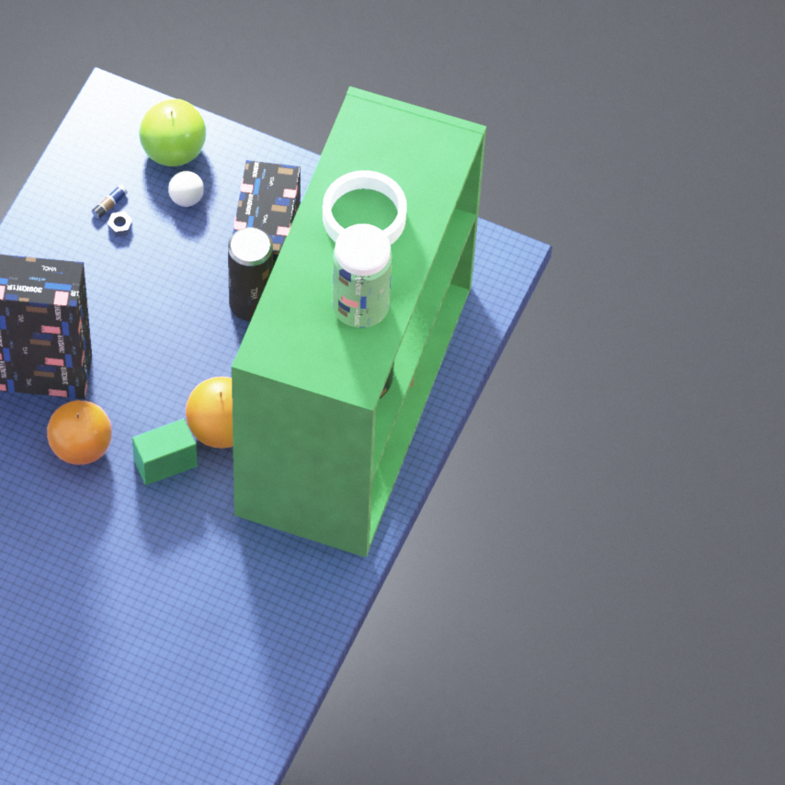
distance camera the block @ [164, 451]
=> Relative to the camera, the block @ [164, 451] sits at a depth of 4.08 m.
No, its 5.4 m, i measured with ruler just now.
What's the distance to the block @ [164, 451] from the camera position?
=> The block @ [164, 451] has a depth from the camera of 5.4 m.
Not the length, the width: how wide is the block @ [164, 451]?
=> The width of the block @ [164, 451] is 0.1 m.
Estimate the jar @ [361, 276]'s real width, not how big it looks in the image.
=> The true width of the jar @ [361, 276] is 0.08 m.
